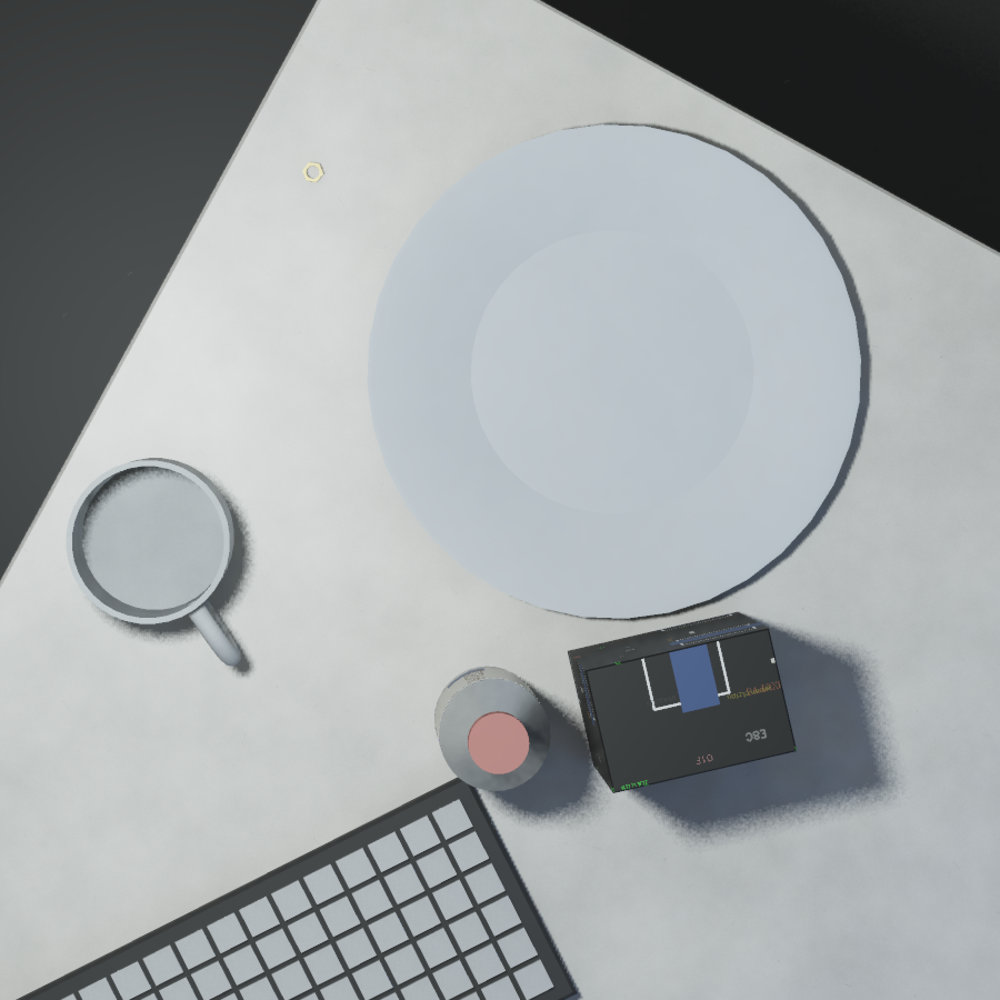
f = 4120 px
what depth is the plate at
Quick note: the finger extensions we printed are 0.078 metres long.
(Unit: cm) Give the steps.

Real size ≈ 25.8 cm
Endpoints: (387, 278), (841, 464)
Apparent size = √((841 − 387)² + (464 − 278)²) = 491 px
Depth = focal length × real size / apparent size = 4120 × 25.8 / 491 = 216.5 cm
